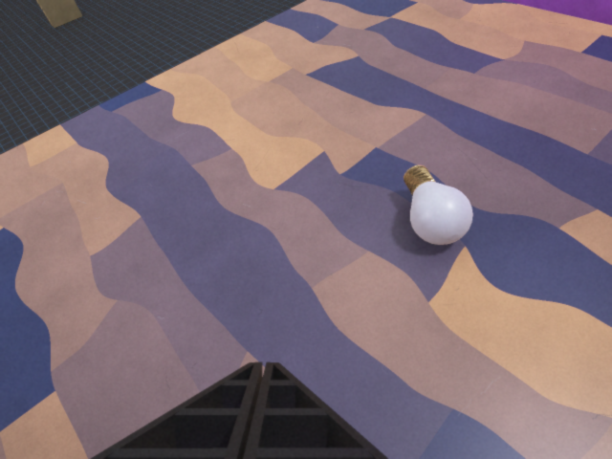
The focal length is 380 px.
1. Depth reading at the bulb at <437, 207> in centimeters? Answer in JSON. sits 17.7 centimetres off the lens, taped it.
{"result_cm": 17.7}
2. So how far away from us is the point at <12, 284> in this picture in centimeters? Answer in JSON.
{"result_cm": 21.5}
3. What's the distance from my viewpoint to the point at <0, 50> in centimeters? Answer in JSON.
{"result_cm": 208.4}
